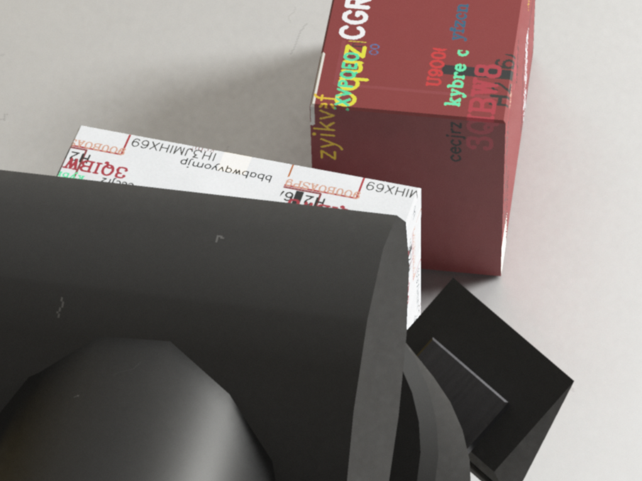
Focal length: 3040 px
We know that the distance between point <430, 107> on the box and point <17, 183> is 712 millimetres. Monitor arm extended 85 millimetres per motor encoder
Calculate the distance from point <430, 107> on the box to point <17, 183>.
It's 712 millimetres, as stated.

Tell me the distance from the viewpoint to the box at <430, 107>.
Depth: 1416 millimetres.

